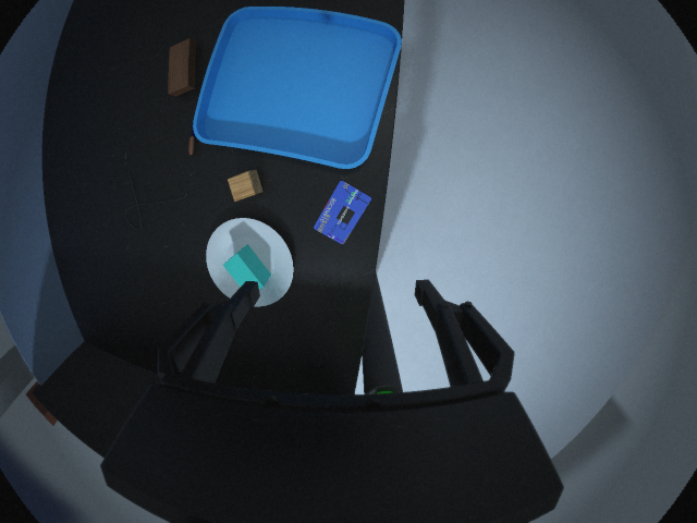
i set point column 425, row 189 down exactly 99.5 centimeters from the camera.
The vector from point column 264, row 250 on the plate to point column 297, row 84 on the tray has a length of 26.5 centimeters.
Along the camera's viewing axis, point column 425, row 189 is 99.5 centimeters out.
